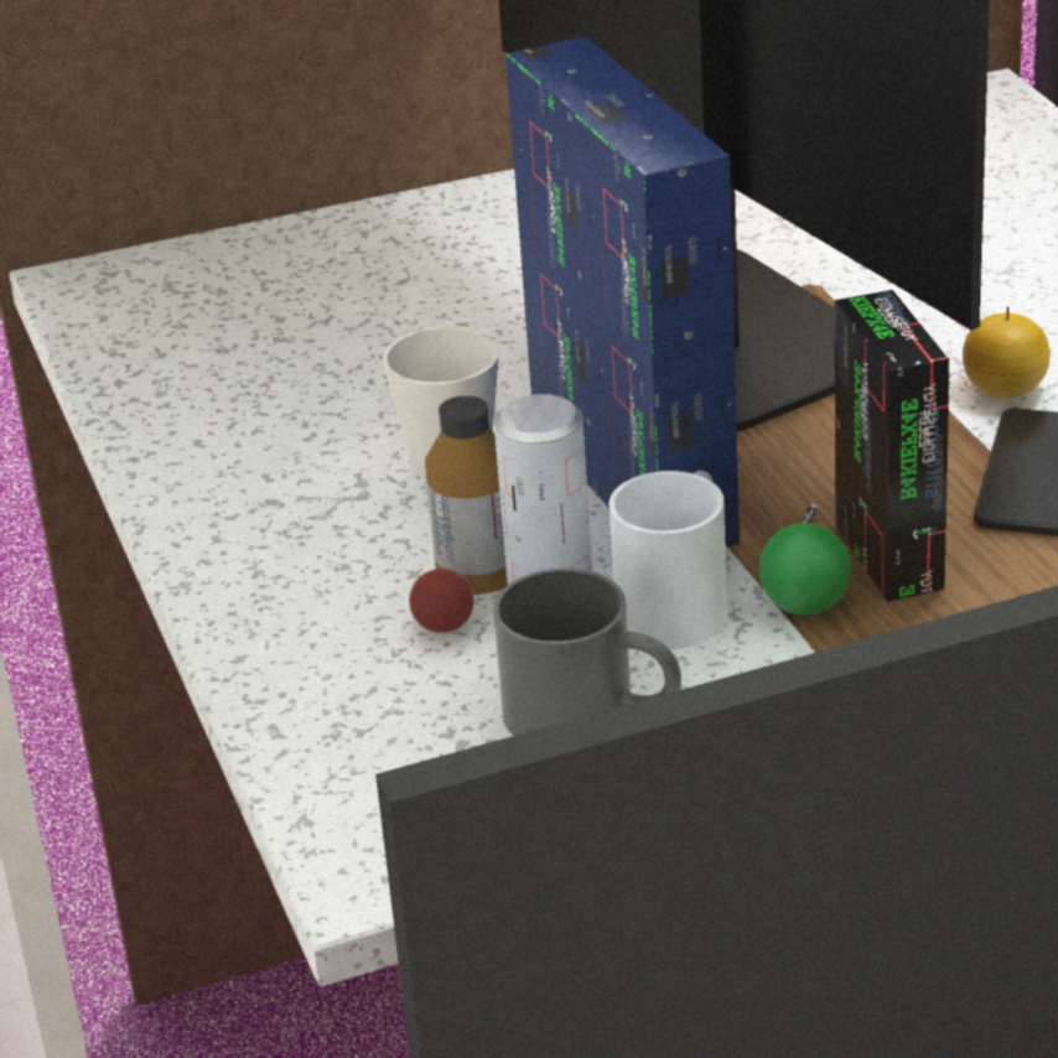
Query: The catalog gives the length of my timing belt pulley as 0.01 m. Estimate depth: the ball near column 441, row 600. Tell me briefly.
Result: Looks like 1.67 m.
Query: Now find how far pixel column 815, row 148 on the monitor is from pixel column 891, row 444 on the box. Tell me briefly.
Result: approx 0.25 m
